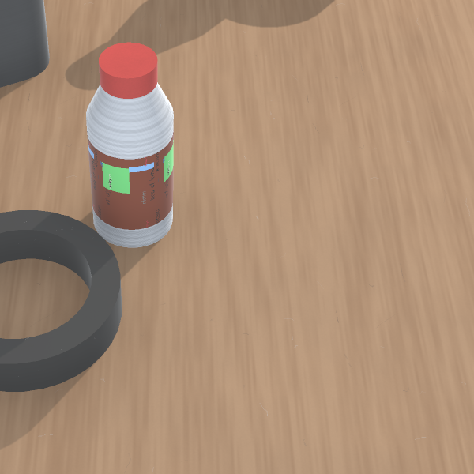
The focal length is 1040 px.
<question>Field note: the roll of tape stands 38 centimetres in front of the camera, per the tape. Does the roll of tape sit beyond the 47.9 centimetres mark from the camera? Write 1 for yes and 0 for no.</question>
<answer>0</answer>
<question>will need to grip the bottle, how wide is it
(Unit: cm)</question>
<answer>About 3.4 centimetres.</answer>
